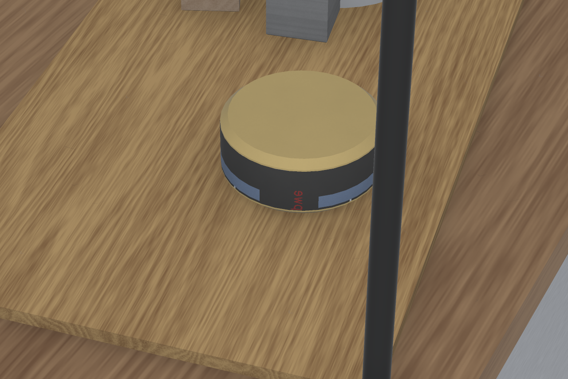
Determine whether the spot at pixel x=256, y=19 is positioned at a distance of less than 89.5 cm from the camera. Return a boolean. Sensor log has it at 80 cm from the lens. True
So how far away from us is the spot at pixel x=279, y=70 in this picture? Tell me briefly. 76.5 cm from the camera.
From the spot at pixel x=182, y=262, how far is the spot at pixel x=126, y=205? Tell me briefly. 4.5 cm
